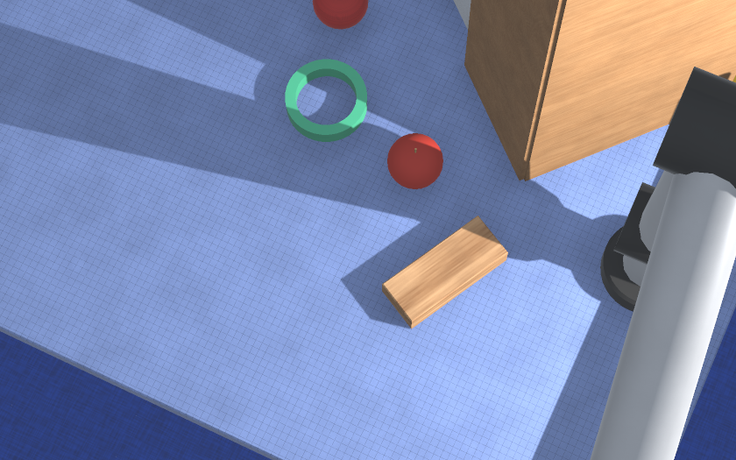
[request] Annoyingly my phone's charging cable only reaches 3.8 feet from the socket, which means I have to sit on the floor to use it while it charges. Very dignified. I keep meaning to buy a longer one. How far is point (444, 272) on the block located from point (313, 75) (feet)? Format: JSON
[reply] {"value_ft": 1}
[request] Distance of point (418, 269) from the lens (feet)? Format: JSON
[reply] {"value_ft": 6.2}
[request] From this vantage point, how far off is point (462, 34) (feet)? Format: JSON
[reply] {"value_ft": 6.7}
